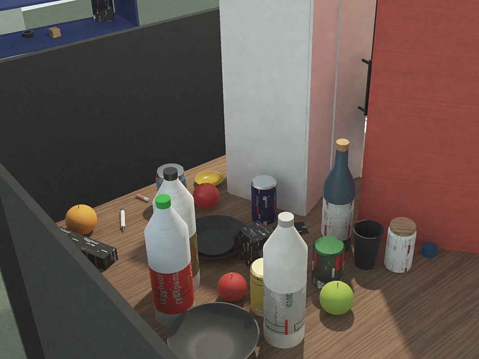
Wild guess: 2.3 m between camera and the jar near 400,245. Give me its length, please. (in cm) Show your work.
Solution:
Depth ≈ 154.0 cm
Edges: (396, 272), (404, 217)
Apparent size = sqrt((404 - 396)^2 + (272 - 217)^2) = 56 px
Focal length ≈ 650 px
True size = depth * apparent size / focal length = 154.0 * 56 / 650 = 13.3 cm
